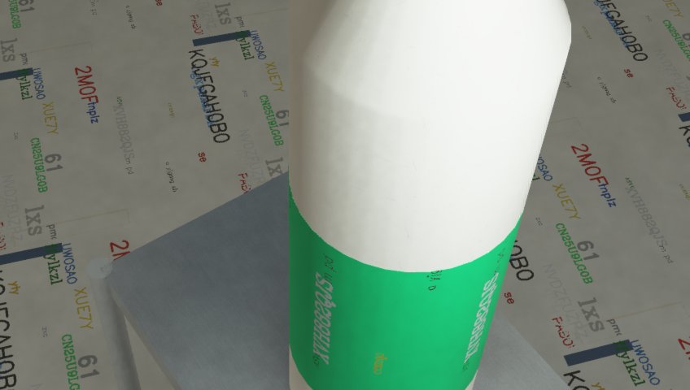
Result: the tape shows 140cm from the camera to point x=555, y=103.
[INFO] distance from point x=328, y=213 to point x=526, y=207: 95.5cm
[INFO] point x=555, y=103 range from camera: 140cm
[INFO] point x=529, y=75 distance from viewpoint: 31.4cm
